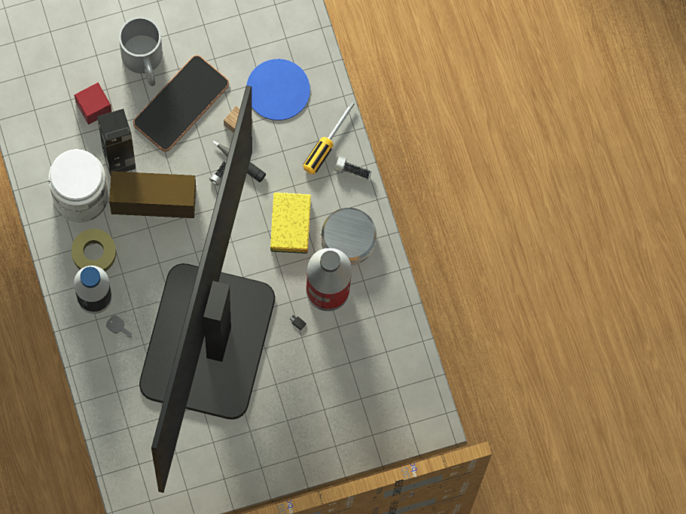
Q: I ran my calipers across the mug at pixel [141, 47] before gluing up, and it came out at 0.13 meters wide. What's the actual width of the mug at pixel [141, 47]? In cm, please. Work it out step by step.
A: Physical size ≈ 13.0 cm (as stated)
Answer: 13.0 cm
